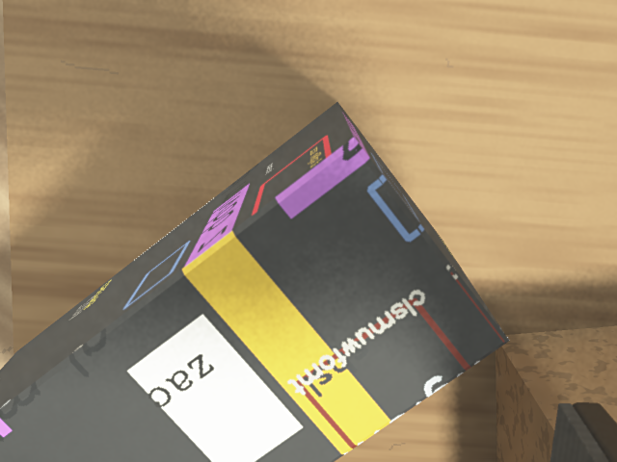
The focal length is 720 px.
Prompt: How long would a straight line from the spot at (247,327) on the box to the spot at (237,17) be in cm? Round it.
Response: 7 cm.

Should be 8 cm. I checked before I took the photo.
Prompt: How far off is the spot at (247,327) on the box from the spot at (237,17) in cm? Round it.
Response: 8 cm.

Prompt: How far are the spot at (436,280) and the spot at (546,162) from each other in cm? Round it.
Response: 7 cm.

